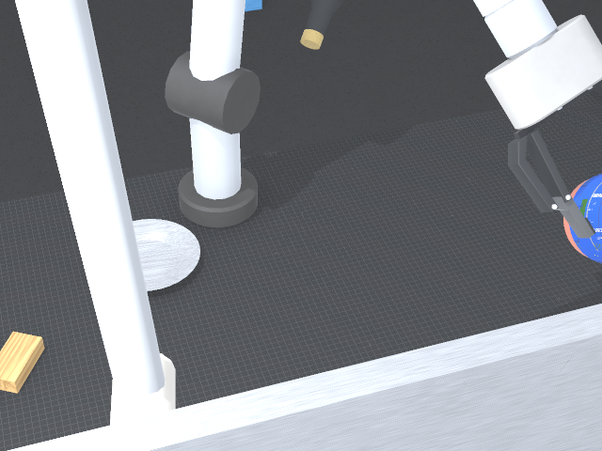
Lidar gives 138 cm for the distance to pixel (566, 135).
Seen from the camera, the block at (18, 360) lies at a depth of 103 cm.
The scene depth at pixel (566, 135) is 138 cm.
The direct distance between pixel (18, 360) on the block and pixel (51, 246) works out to 20 cm.
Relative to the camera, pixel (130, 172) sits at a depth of 220 cm.
